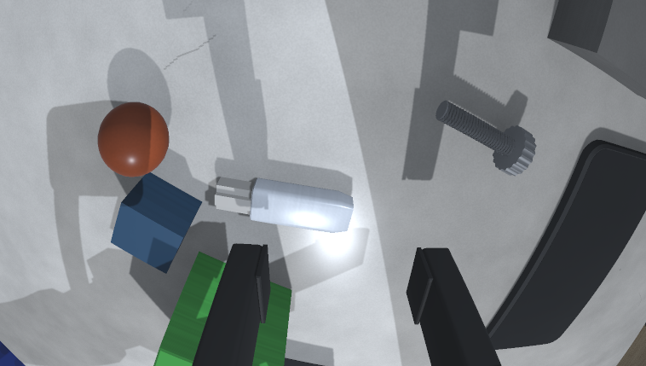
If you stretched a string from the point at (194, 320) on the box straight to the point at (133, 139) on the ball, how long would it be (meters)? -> 0.077 meters
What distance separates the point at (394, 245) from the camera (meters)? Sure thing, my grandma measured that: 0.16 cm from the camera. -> That 0.16 cm doesn't fit this picture. I'd estimate 0.157 meters.
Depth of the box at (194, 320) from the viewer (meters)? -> 0.129 meters
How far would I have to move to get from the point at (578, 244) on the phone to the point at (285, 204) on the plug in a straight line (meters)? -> 0.156 meters
